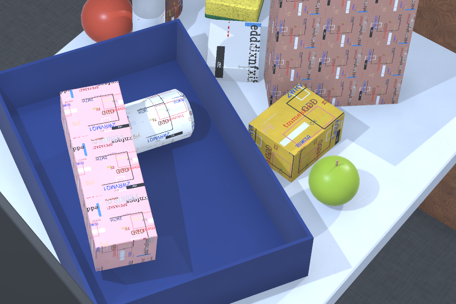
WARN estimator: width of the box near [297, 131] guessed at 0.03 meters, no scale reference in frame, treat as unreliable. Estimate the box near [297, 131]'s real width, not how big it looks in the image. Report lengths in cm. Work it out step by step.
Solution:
Depth: about 163.3 cm
Opposite edges: (264, 157), (328, 102)
Size in the image = sqrt((328 - 264)^2 + (157 - 102)^2) = 84 px
Focal length: about 1320 px
Actual size = depth * size in the image / focal length = 163.3 * 84 / 1320 = 10.4 cm
